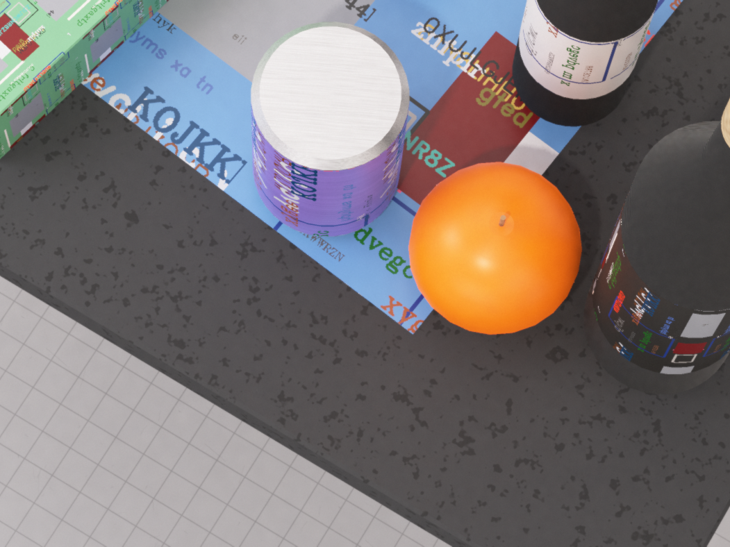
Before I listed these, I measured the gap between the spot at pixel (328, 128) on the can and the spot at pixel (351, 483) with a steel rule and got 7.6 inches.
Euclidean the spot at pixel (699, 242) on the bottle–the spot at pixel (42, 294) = 14.7 inches
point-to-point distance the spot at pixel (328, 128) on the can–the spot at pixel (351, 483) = 7.6 inches
